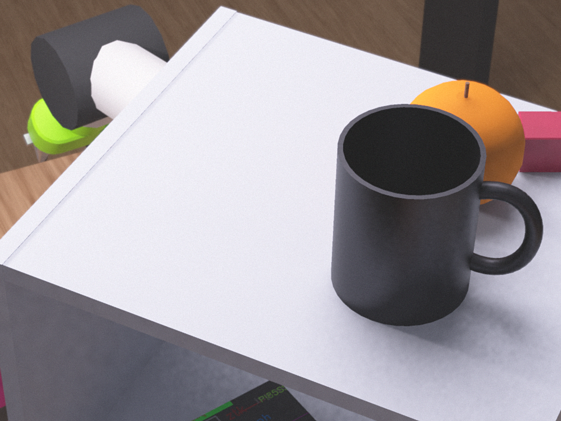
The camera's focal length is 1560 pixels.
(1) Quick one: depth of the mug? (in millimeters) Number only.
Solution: 825
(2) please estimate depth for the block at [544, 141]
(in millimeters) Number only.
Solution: 960
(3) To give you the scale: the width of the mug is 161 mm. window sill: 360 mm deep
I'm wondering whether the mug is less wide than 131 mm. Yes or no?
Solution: No.
